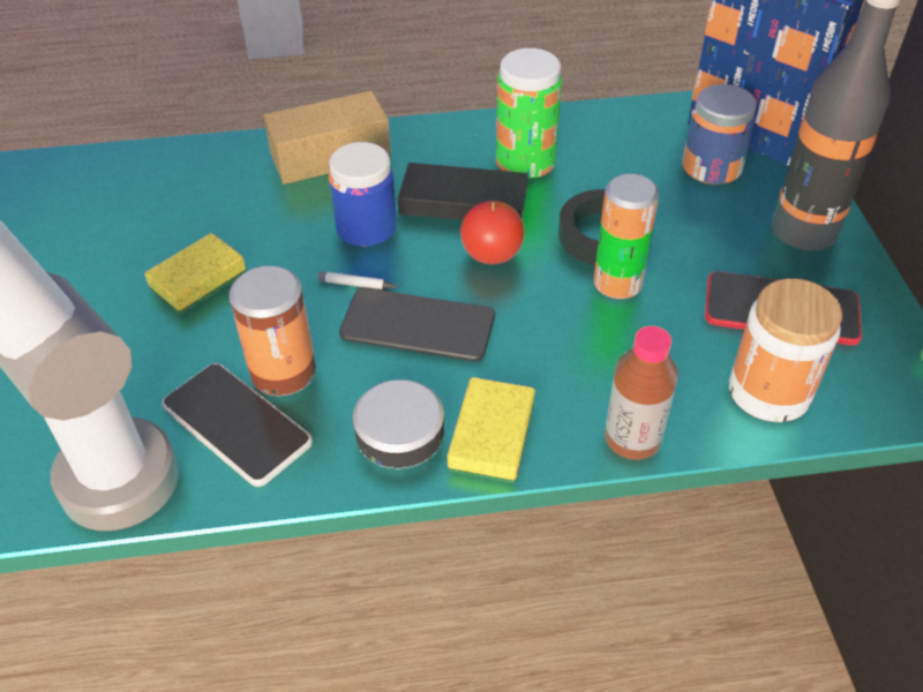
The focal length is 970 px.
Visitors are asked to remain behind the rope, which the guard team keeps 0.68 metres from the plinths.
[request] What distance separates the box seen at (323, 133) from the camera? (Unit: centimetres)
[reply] 116
